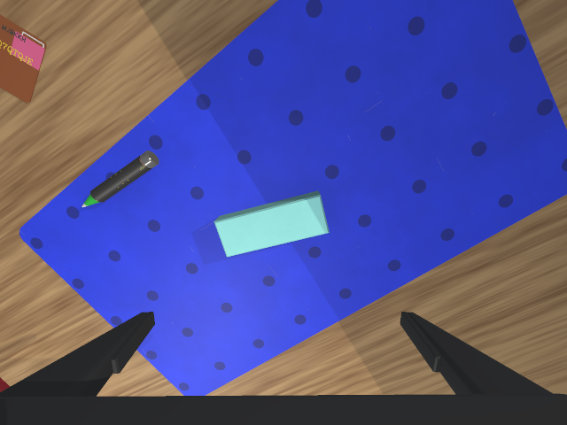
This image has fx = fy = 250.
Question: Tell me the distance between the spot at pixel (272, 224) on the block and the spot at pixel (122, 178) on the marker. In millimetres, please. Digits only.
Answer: 136

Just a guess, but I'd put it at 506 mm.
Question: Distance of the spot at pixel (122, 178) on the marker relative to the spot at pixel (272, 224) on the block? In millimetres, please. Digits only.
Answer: 136

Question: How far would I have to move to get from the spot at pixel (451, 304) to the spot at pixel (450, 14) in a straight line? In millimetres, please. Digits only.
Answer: 257

